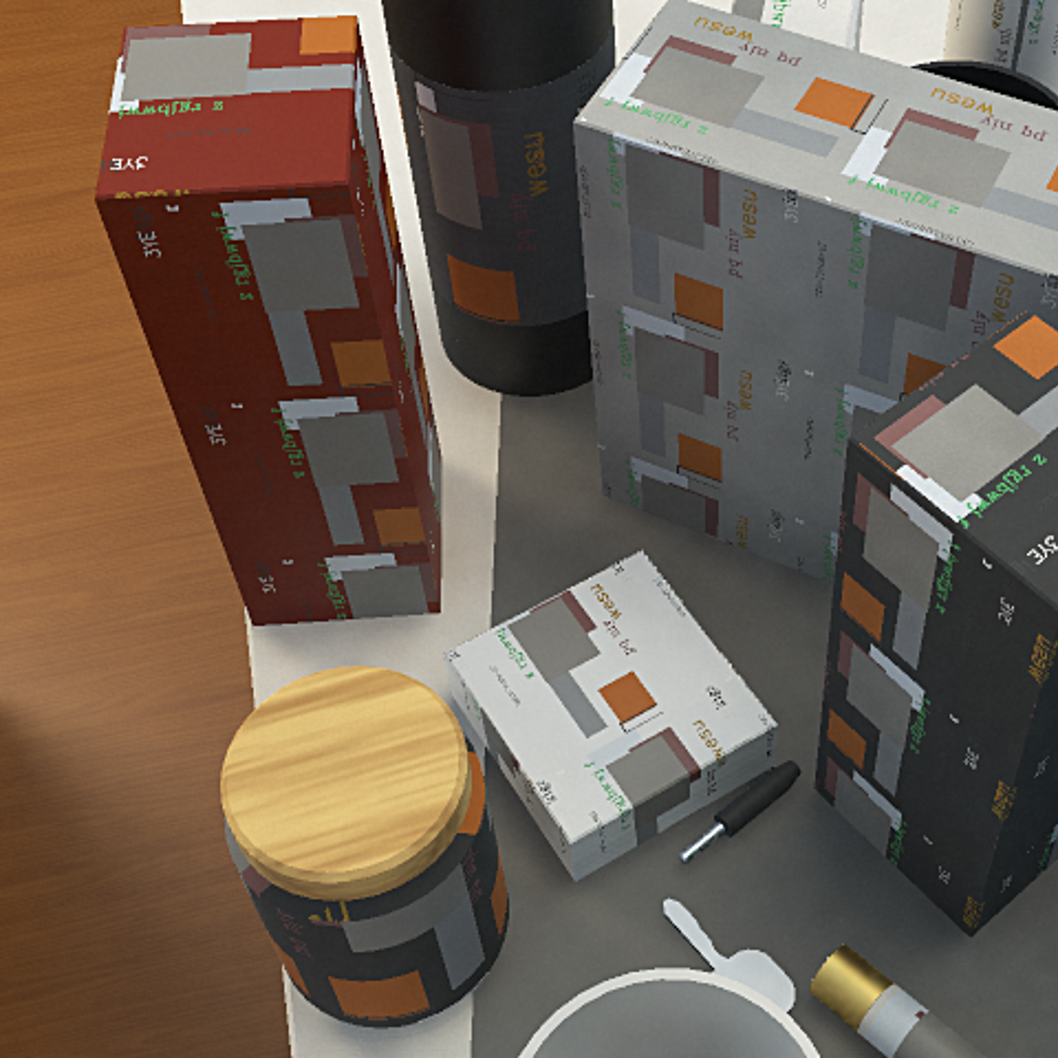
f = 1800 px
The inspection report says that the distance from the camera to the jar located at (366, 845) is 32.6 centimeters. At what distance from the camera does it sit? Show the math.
Distance from the camera = 32.6 cm, as given
So the depth is 32.6 cm.
